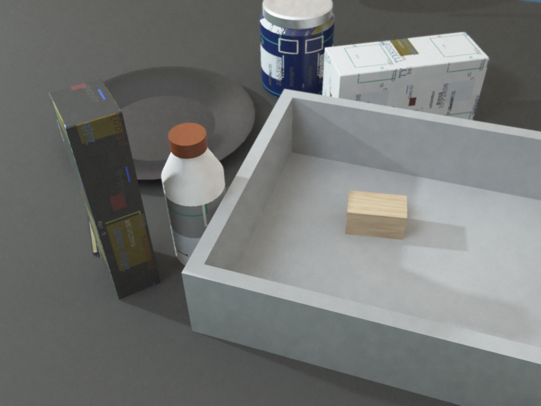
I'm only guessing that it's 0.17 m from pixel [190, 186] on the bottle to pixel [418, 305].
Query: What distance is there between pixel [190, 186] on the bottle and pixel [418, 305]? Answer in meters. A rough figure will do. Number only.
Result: 0.22
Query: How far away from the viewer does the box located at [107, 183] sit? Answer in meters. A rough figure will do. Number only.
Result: 0.43
